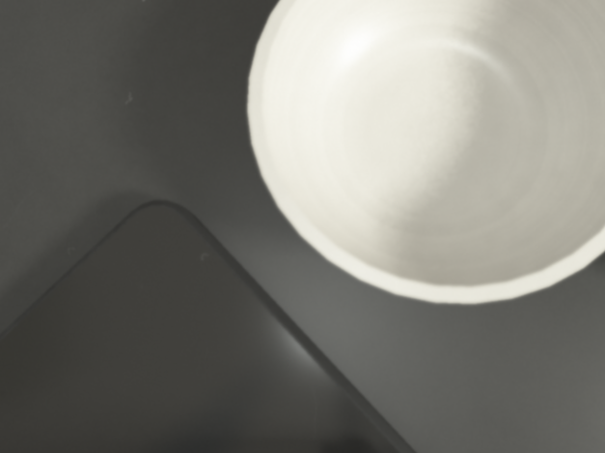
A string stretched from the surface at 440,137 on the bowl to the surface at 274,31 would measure 4.6 cm.
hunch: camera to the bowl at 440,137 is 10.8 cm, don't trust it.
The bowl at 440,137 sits 11.5 cm from the camera.
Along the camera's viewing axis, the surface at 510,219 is 10.7 cm out.
